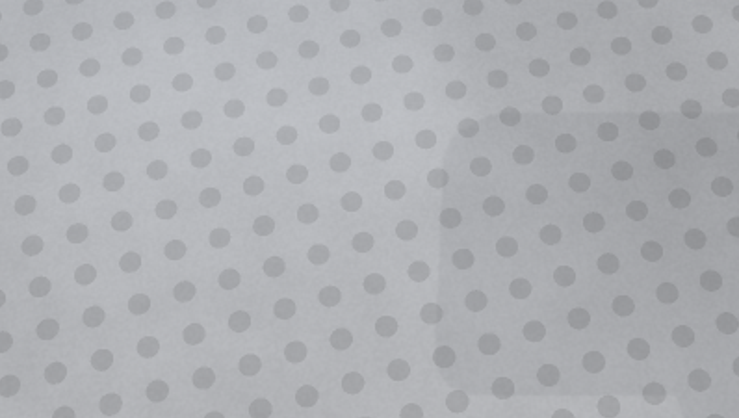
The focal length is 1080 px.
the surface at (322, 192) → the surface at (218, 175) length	0.8in.
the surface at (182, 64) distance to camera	8.6in.
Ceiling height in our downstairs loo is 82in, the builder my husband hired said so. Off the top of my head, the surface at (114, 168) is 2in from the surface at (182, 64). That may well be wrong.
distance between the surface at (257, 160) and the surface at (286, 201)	0.4in.
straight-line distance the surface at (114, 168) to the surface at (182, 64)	1in.
